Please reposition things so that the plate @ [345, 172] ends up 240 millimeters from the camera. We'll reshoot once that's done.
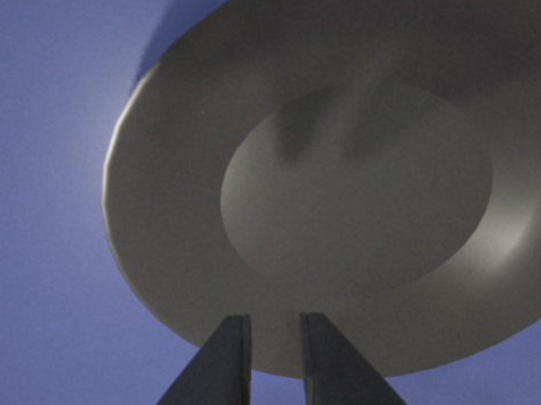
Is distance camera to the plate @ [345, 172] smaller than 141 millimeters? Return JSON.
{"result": false}
